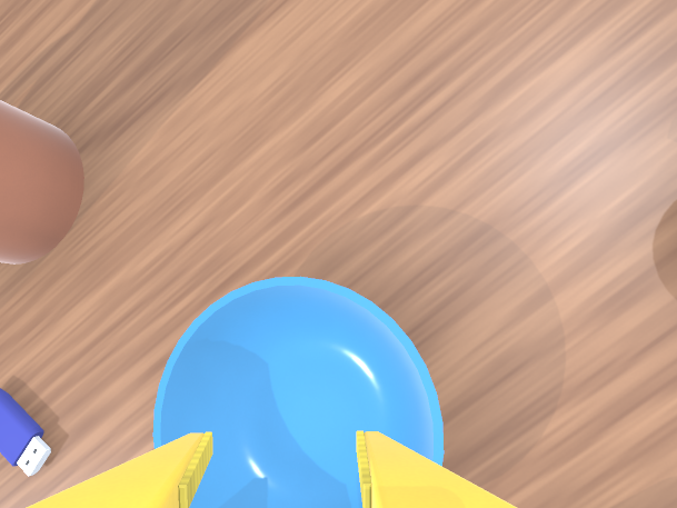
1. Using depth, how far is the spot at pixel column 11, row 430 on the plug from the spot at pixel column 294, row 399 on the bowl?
About 13.1 centimetres
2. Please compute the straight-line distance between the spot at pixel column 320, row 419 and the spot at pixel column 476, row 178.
About 10.7 centimetres
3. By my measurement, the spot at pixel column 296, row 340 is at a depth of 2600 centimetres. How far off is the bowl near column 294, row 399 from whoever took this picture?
About 20.5 centimetres
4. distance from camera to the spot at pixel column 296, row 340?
It looks closer to 20.6 centimetres, so I'd double-check that 2600 centimetres.
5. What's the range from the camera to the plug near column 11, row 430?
About 23.3 centimetres
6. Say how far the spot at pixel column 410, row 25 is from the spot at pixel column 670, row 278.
About 13.4 centimetres
